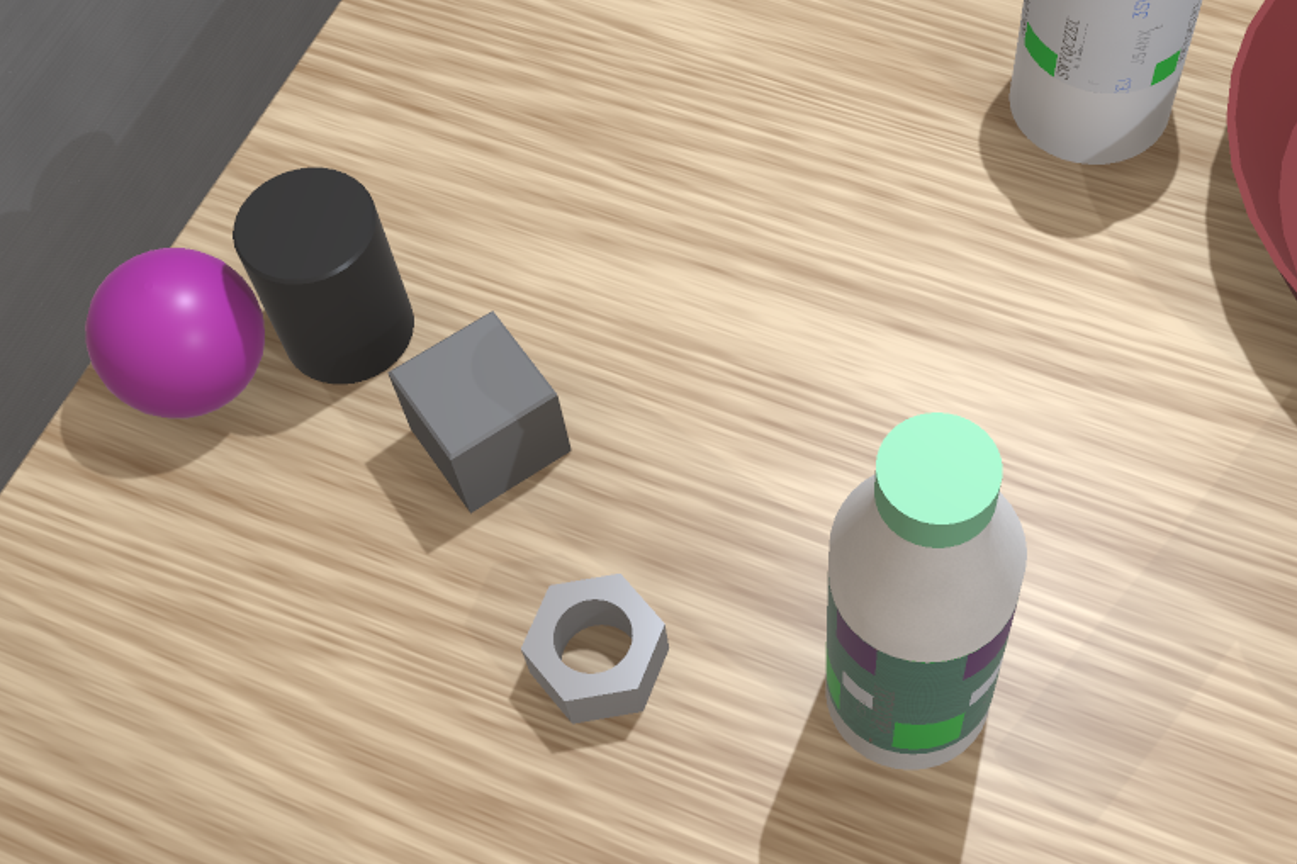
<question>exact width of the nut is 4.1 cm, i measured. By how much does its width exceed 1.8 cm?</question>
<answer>2.3 cm</answer>
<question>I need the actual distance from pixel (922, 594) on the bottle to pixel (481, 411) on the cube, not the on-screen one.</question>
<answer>17.4 cm</answer>
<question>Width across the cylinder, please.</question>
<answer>4.3 cm</answer>
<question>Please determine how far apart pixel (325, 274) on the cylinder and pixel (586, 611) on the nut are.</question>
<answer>12.9 cm</answer>
